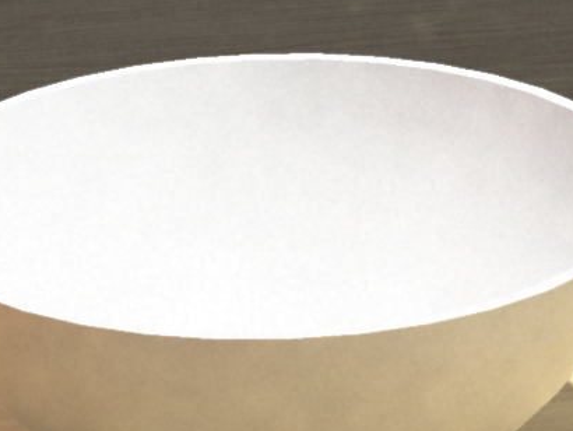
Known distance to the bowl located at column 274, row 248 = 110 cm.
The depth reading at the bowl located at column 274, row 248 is 110 cm.
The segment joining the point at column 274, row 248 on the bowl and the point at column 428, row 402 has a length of 14 cm.
